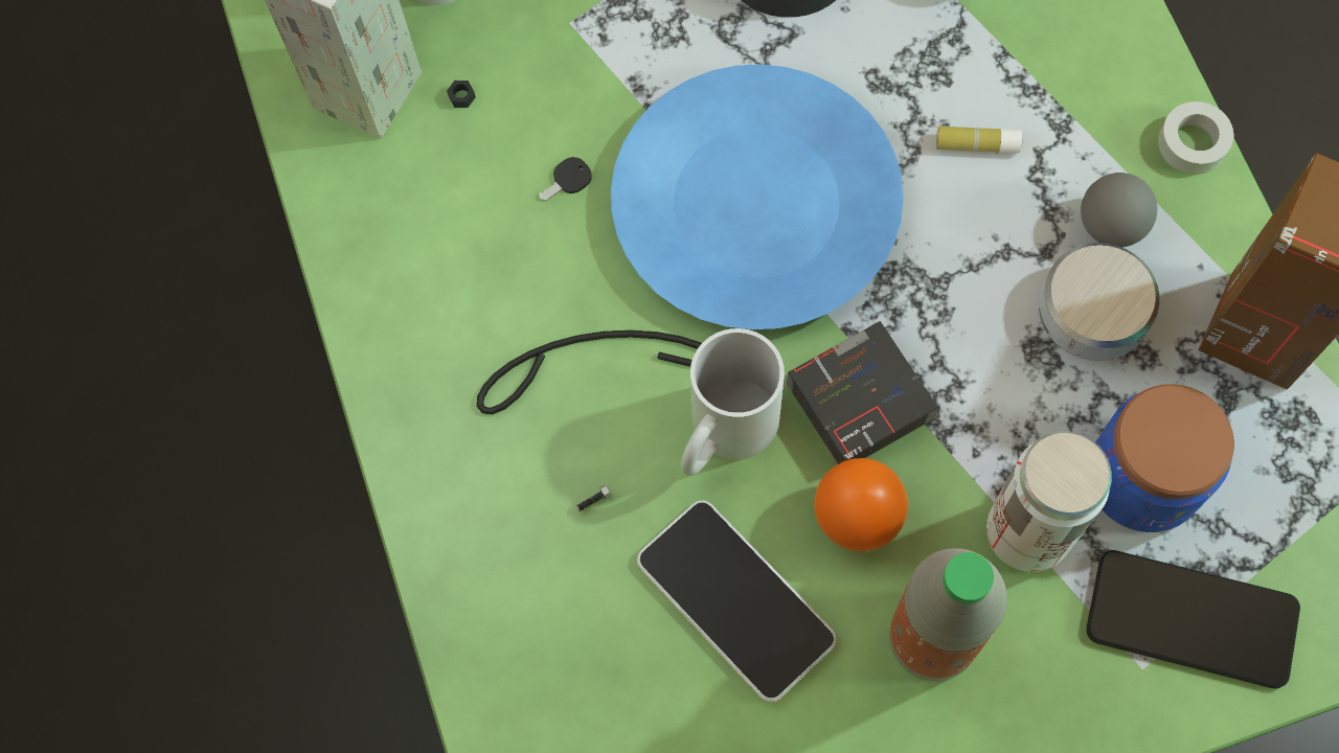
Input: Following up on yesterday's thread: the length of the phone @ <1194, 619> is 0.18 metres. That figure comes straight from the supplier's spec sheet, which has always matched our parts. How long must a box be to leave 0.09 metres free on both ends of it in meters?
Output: 0.36 metres
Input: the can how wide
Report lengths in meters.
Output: 0.11 metres
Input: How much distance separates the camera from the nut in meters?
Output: 1.78 metres
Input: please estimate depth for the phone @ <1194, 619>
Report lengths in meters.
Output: 1.58 metres
